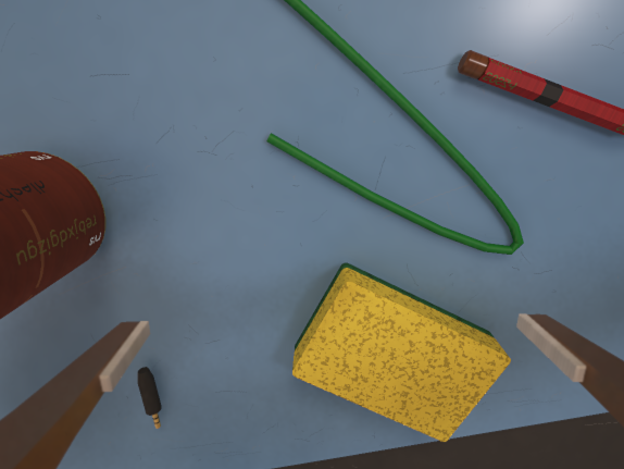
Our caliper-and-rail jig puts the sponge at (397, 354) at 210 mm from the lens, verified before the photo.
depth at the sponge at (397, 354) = 210 mm
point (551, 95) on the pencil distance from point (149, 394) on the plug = 284 mm
